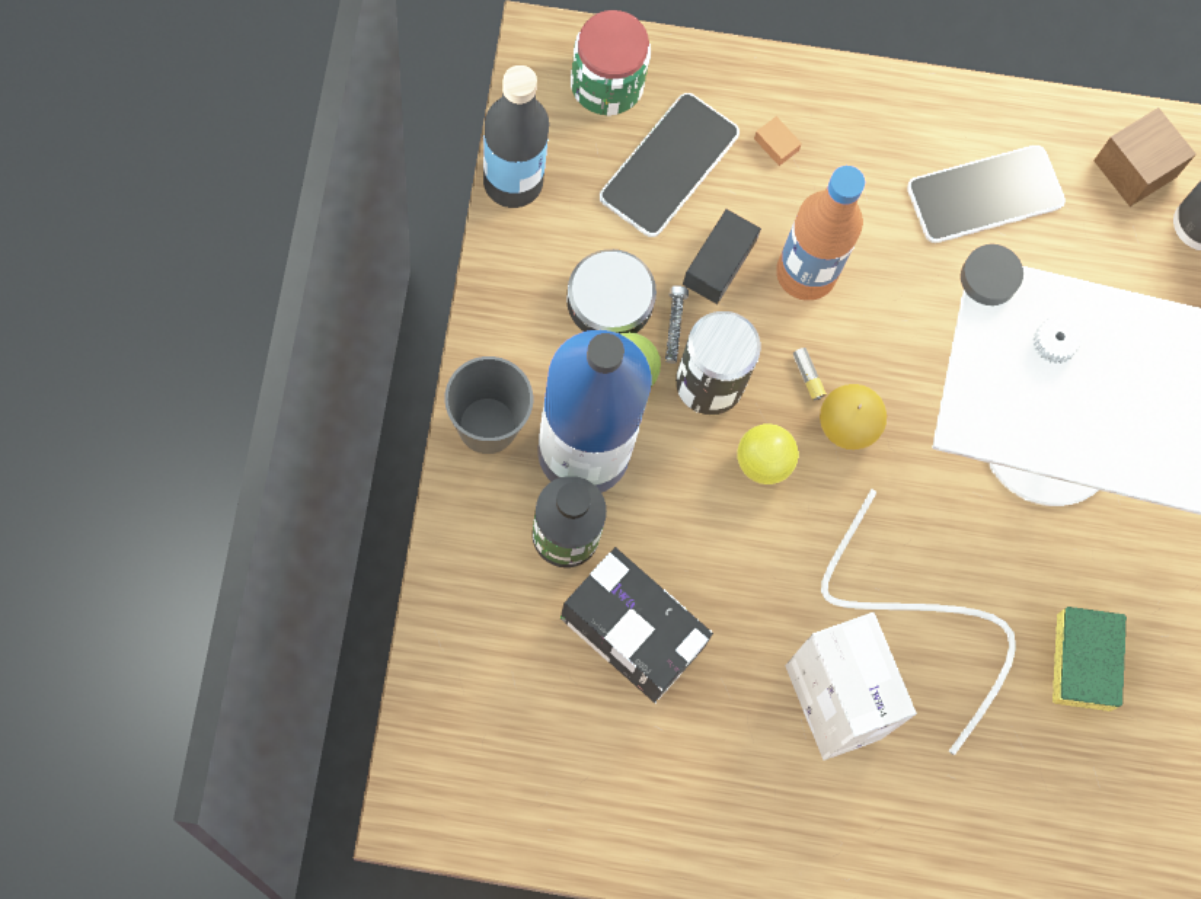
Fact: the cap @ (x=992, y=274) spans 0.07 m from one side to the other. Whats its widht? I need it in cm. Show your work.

True size = 7.0 cm (your figure)
No estimate is needed, so the answer is 7.0 cm.
